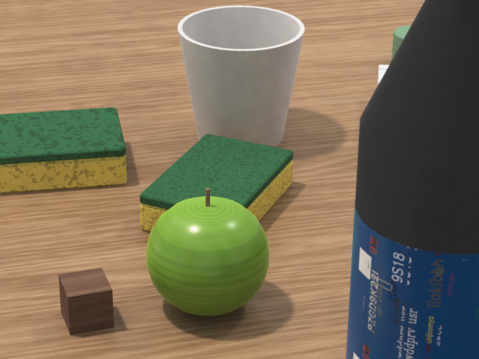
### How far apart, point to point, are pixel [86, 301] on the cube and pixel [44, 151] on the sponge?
174 mm

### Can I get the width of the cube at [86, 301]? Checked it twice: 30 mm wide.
30 mm

